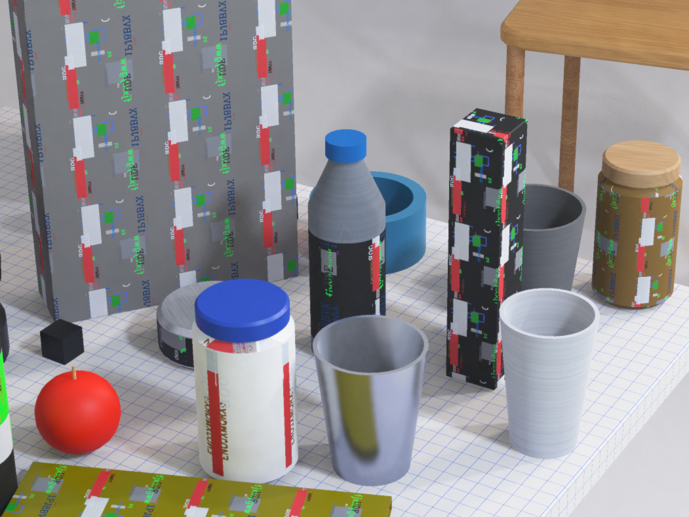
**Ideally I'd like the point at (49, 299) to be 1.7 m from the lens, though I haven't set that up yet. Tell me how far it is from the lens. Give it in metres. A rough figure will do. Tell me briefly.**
Around 1.5 m.

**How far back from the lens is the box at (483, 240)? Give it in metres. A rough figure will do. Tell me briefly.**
Somewhere near 1.3 m.

